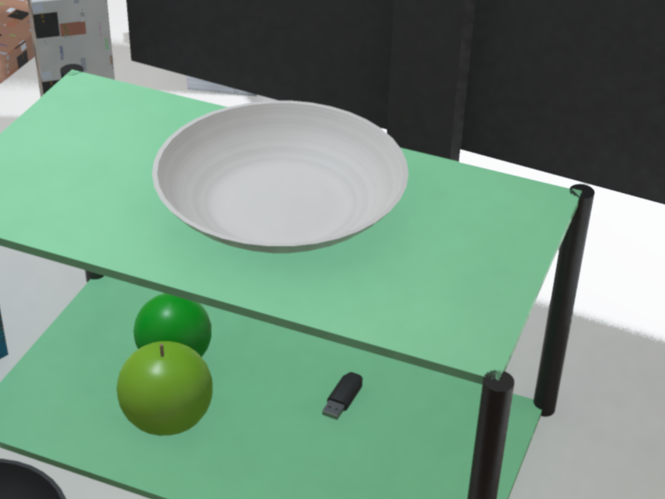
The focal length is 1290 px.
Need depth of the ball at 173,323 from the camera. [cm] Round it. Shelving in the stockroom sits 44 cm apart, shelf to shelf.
92 cm
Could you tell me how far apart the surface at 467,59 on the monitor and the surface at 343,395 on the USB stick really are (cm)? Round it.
27 cm
